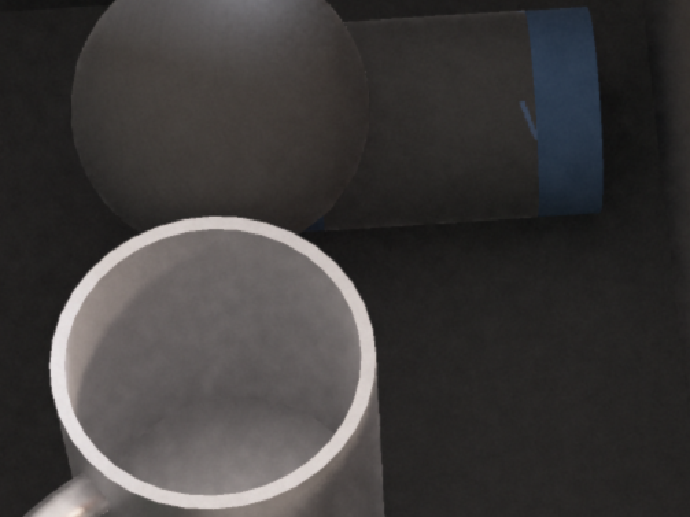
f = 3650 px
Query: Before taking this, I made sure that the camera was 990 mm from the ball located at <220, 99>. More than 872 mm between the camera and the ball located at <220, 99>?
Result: yes
